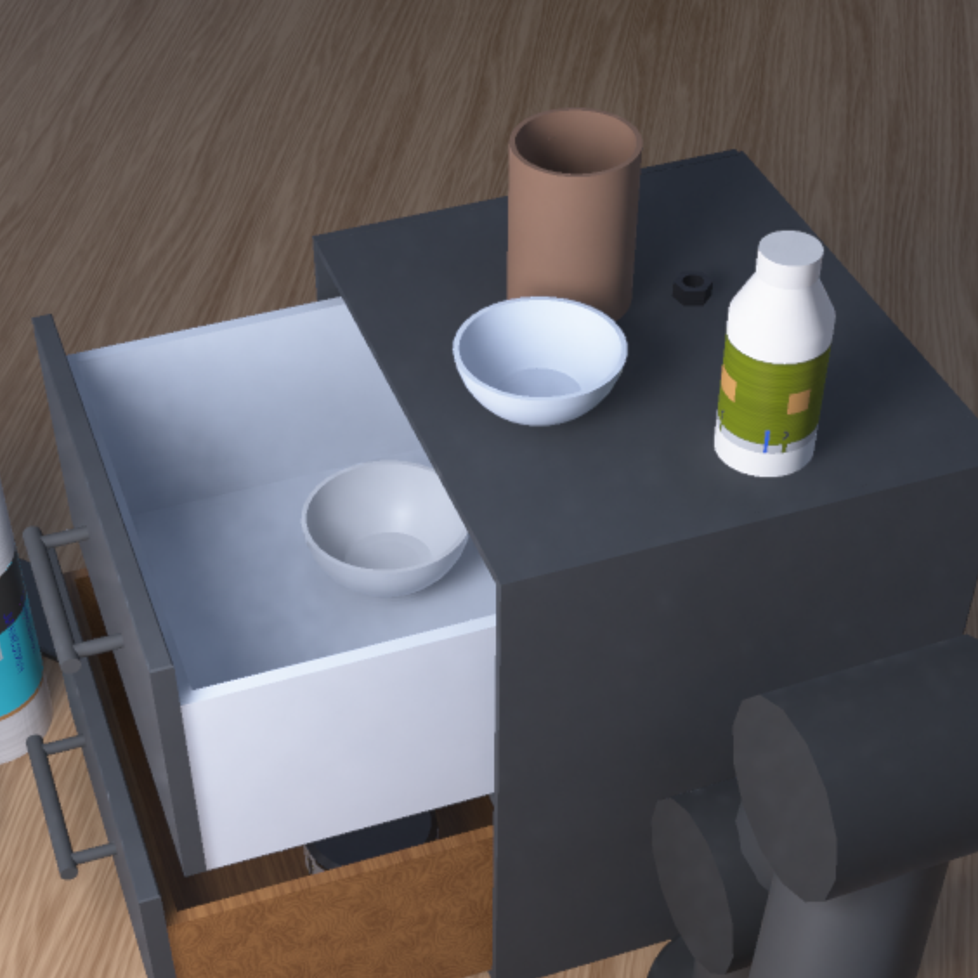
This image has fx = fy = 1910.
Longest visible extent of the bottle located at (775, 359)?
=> about 12.4 cm
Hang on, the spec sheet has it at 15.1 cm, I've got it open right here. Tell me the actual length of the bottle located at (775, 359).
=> 15.1 cm
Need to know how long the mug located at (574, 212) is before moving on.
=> about 12.7 cm
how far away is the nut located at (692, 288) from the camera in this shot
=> about 129.8 cm
